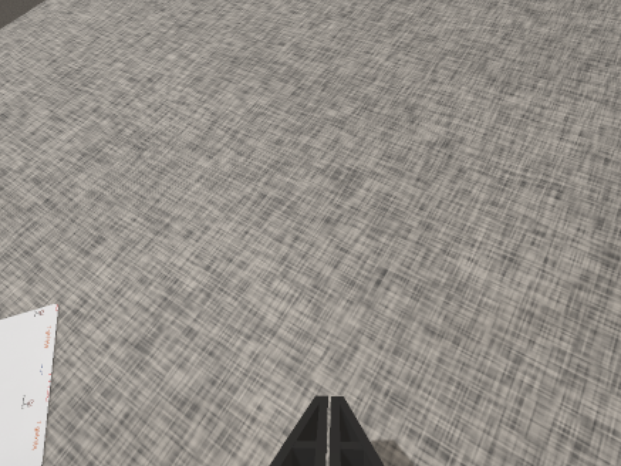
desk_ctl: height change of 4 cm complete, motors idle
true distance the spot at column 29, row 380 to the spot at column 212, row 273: 11 cm
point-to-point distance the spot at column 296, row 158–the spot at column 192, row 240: 9 cm
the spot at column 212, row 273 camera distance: 21 cm
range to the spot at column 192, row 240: 22 cm
